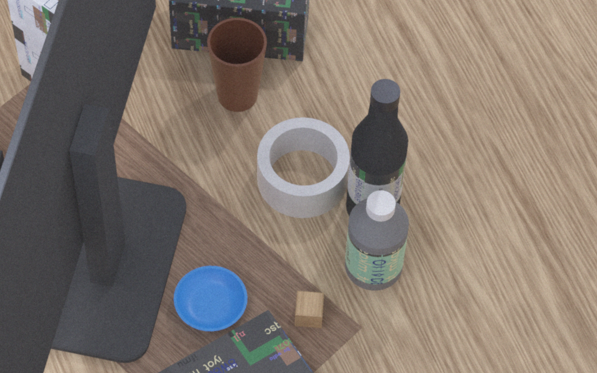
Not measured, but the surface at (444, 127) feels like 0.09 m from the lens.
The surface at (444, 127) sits 2.12 m from the camera.
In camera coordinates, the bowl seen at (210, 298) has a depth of 2 m.
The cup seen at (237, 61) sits 2.12 m from the camera.
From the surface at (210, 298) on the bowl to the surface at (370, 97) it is 0.3 m.
